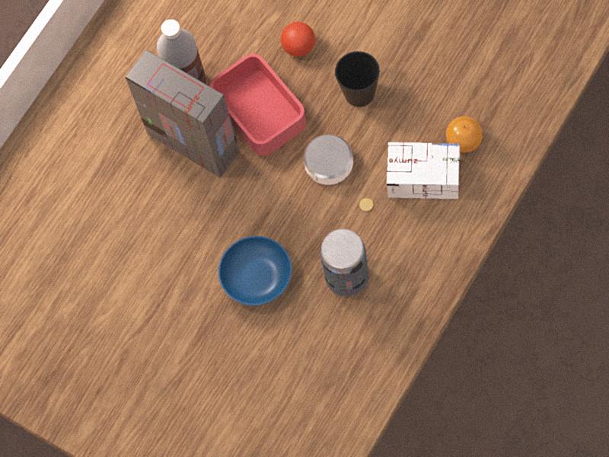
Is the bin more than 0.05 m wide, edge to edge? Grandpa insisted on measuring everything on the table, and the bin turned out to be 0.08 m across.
yes
